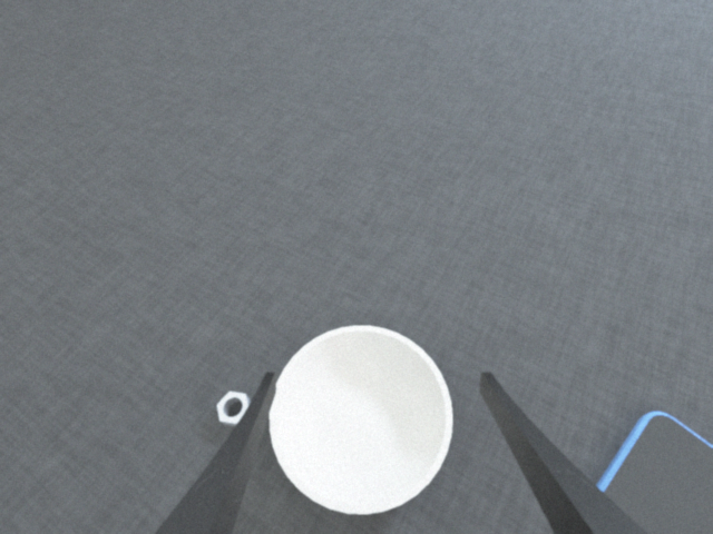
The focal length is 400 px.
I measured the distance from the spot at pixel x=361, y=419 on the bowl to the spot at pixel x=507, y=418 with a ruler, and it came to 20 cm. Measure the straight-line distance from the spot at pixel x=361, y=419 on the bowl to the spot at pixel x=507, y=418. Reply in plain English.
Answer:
I get 20 cm.
